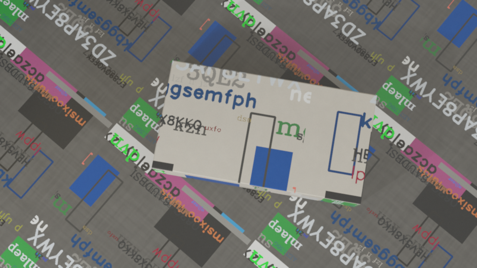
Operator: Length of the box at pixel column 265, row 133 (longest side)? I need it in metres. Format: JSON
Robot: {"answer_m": 0.172}
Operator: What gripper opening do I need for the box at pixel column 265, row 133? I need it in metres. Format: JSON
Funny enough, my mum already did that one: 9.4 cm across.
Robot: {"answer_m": 0.094}
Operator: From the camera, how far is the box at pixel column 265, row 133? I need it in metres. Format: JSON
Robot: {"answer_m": 0.623}
